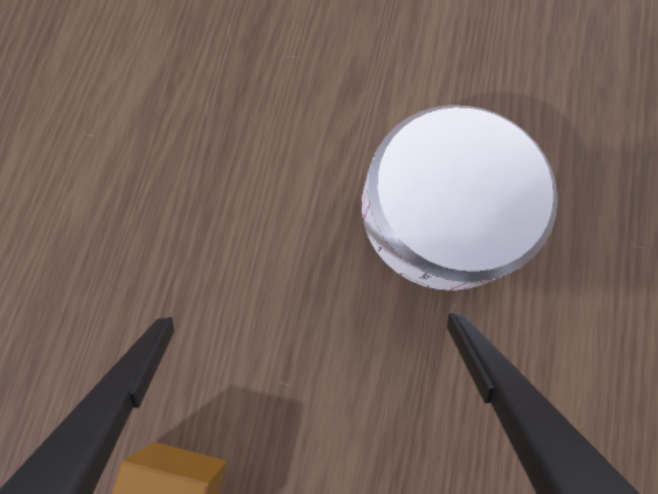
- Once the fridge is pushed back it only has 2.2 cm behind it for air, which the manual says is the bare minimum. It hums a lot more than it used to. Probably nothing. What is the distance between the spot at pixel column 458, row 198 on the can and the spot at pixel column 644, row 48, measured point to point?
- 16.5 cm
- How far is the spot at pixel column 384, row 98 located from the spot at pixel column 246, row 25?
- 9.4 cm
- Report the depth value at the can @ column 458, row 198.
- 18.9 cm
